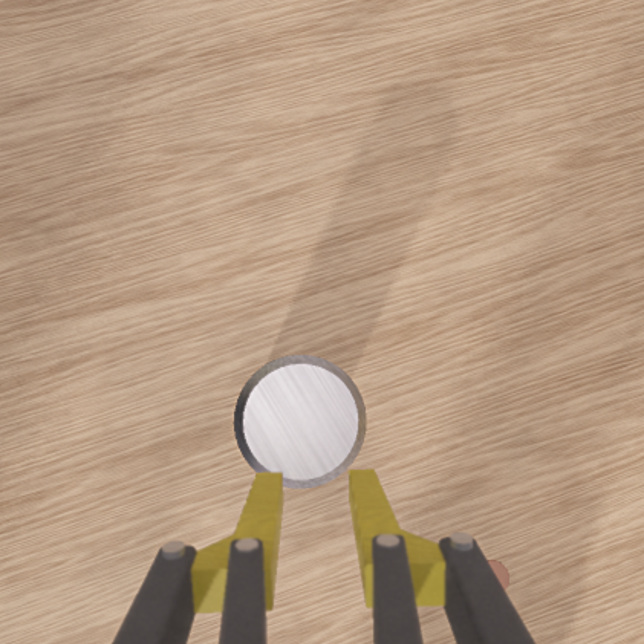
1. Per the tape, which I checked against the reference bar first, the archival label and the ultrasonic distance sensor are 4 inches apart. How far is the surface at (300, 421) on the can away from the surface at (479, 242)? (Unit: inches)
Approximately 8 inches.
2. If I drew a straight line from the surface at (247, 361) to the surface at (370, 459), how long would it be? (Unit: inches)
Approximately 4 inches.
